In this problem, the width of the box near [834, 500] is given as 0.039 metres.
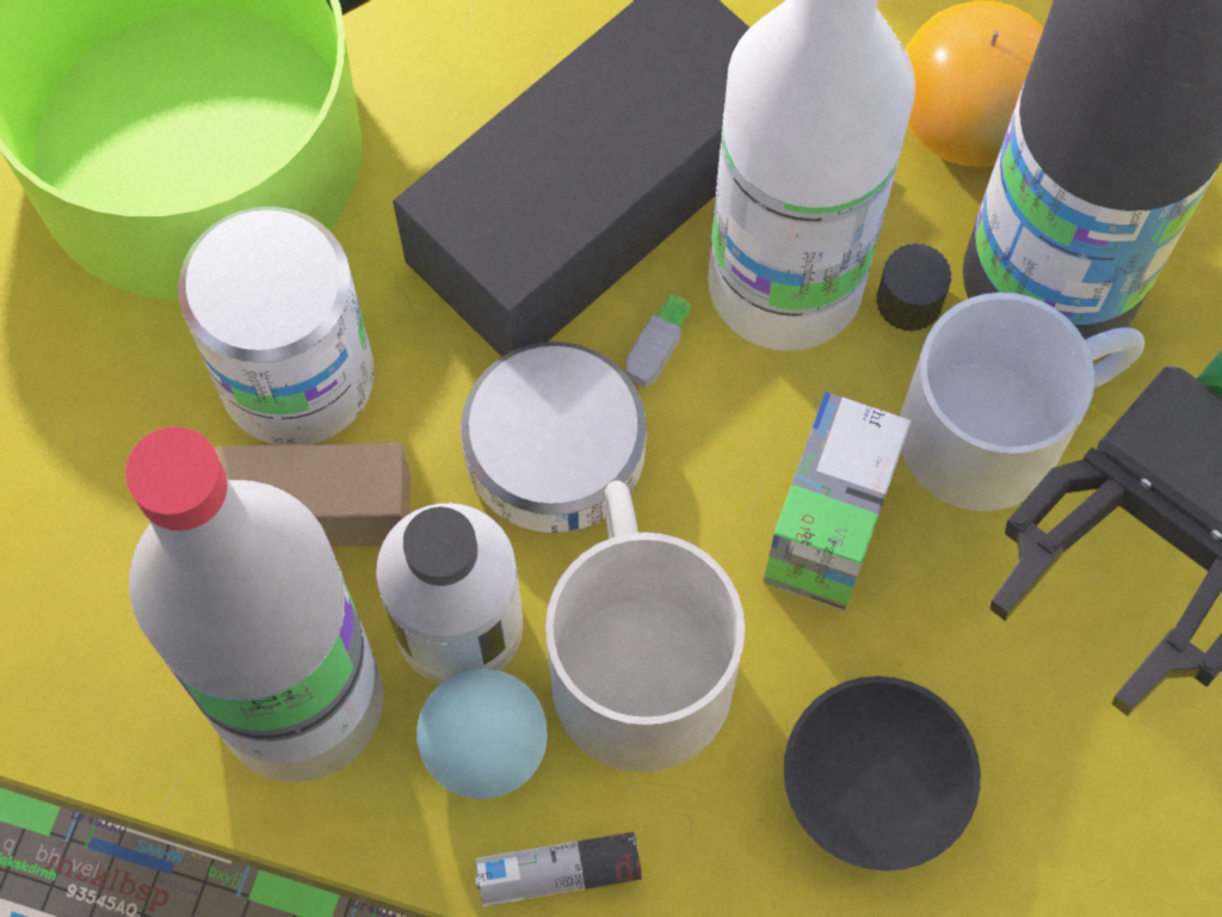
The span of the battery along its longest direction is 0.071 metres.
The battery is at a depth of 0.925 metres.
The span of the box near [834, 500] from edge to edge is 0.039 metres.
